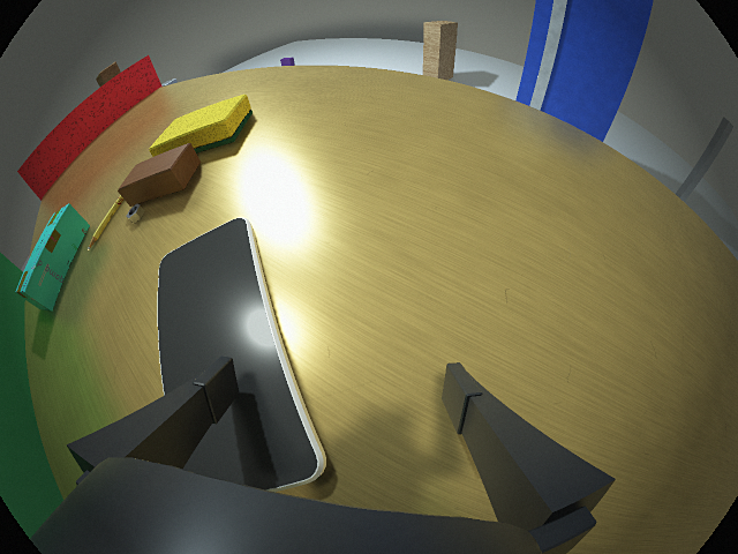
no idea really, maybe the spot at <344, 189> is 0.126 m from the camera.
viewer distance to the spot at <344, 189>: 0.162 m
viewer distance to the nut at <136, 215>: 0.169 m
